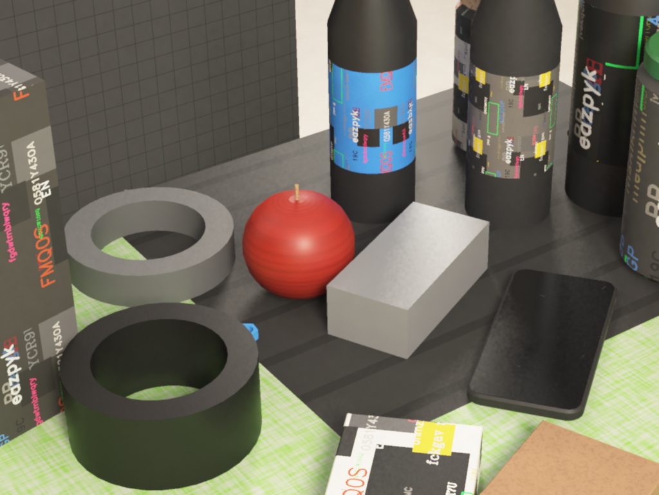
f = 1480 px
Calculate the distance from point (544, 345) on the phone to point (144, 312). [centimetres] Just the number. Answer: 23.9
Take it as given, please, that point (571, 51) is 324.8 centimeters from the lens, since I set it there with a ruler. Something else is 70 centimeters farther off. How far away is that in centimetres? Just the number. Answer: 394.8
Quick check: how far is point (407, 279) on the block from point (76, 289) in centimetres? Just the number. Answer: 20.8
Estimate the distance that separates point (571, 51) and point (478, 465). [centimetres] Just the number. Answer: 261.9
